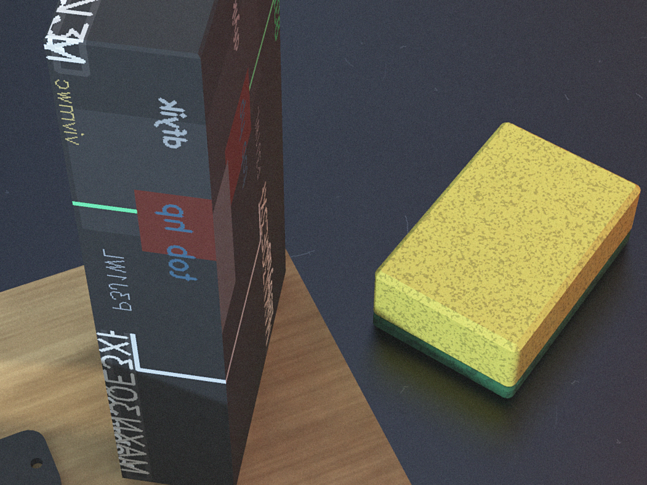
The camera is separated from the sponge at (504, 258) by 55 centimeters.
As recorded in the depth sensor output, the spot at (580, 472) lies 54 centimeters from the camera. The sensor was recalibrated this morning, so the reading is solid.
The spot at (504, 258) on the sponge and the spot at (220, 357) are 13 centimeters apart.
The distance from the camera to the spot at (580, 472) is 54 centimeters.
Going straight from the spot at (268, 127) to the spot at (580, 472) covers 16 centimeters.
